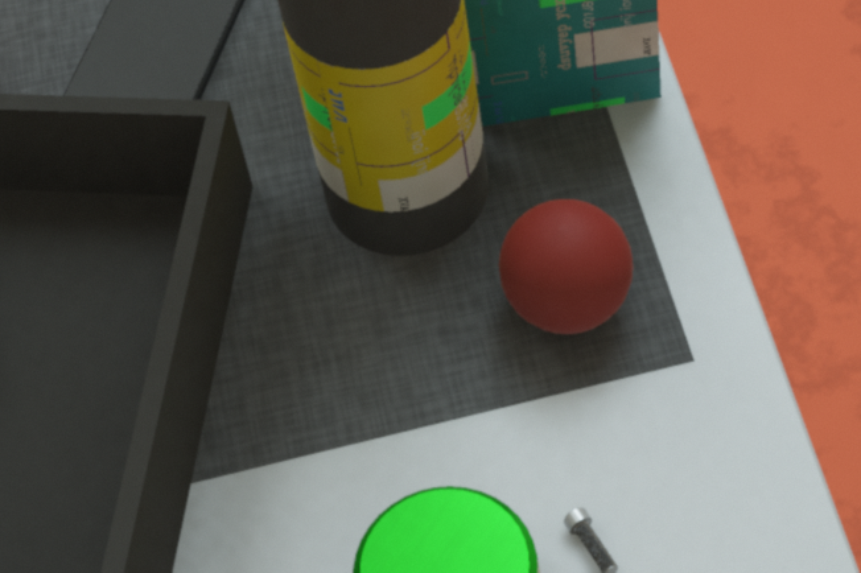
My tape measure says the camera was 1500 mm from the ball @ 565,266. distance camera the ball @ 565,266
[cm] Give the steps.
Distance = 150.0 cm (from the question)
Answer: 150.0 cm
